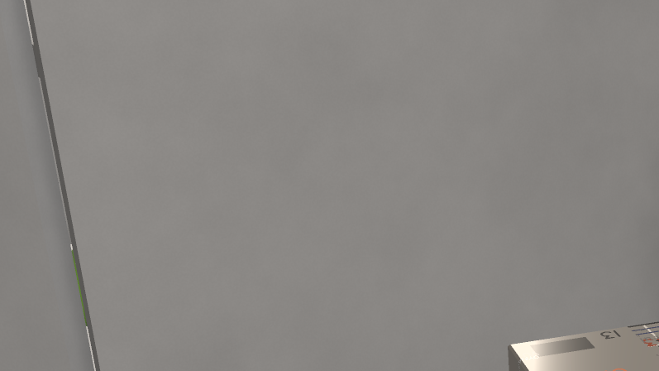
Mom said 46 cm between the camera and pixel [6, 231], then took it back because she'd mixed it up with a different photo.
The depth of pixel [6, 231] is 38.6 cm.
